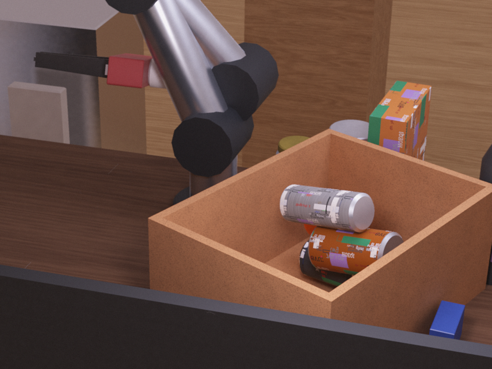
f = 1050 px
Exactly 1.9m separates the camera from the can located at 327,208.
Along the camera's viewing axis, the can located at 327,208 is 1.9m out.
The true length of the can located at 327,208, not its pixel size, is 0.2m.
